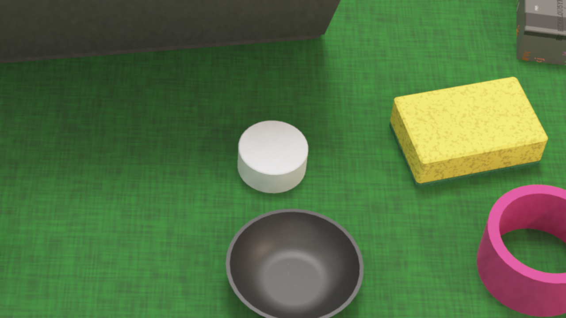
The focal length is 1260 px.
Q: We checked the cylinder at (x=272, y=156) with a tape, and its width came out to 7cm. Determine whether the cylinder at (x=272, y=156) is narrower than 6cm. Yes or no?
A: No
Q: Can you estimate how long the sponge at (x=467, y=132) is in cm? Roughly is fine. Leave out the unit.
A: 15
